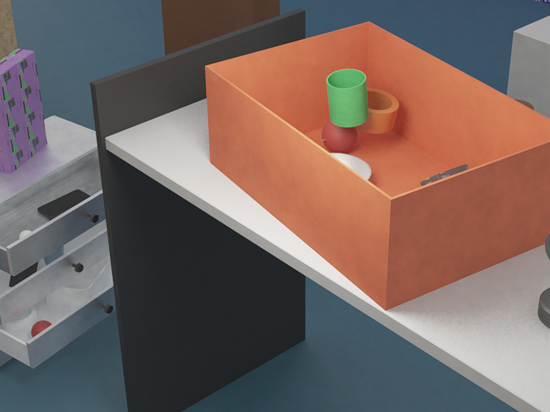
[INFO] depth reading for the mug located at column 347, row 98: 2.11 m
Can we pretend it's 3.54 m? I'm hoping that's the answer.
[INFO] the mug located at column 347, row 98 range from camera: 2.11 m
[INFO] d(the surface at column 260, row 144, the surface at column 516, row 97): 2.35 m
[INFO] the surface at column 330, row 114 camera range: 2.17 m
